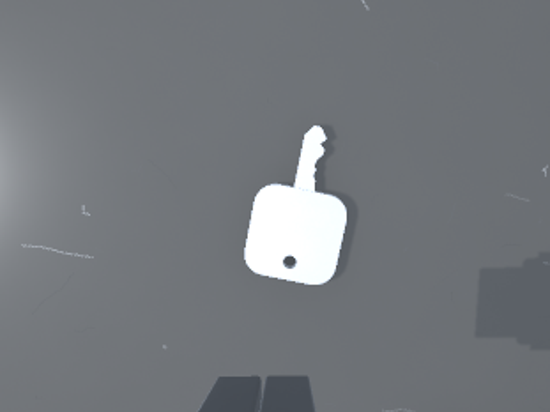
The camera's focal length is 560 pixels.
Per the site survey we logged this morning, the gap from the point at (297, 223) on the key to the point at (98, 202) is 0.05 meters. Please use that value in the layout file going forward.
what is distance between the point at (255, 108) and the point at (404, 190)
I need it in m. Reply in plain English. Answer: Measured in 3D, the distance from the point at (255, 108) to the point at (404, 190) is 0.04 meters.
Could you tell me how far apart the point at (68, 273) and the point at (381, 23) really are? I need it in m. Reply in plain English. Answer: The 3D distance between the point at (68, 273) and the point at (381, 23) comes to 0.1 meters.
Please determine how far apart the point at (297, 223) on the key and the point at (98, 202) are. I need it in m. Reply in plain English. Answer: From the point at (297, 223) on the key to the point at (98, 202) it is 0.05 meters.
